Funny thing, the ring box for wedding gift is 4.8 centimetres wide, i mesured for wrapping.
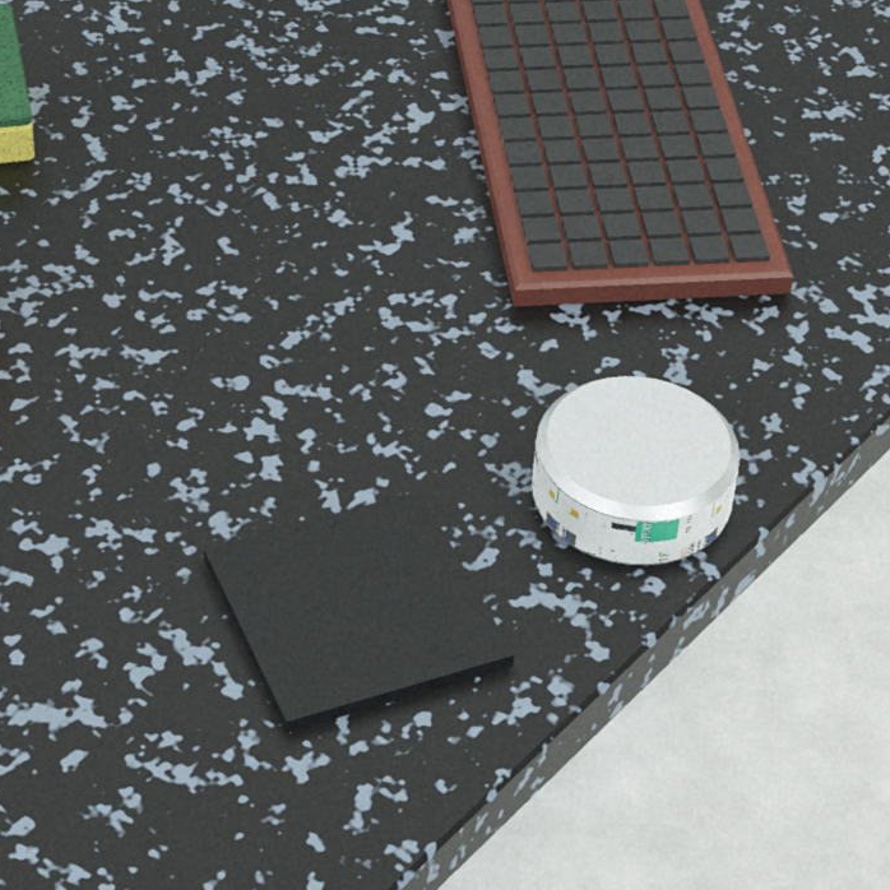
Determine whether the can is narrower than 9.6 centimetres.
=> yes
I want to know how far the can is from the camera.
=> I'd estimate 111.2 centimetres.
